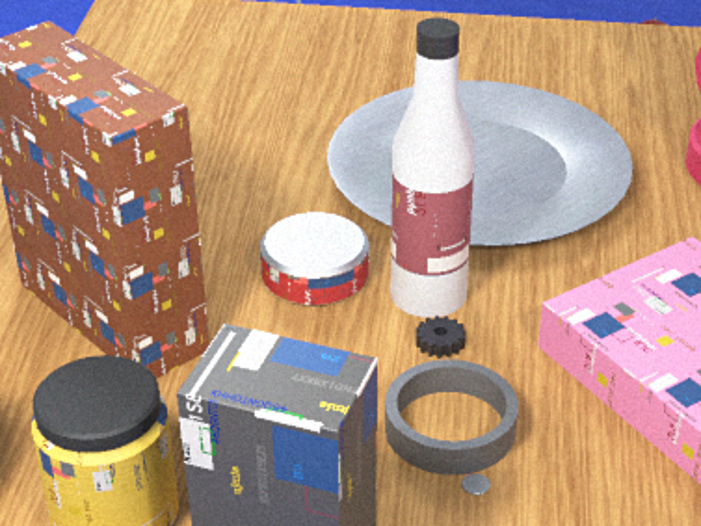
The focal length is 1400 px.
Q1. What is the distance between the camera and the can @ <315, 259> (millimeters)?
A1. About 1076 mm

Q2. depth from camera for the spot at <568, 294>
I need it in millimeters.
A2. About 1025 mm

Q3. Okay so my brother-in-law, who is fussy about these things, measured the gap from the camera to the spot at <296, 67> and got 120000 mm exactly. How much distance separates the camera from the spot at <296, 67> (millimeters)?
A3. About 1390 mm, going by the photo. Is 120000 mm a typo?

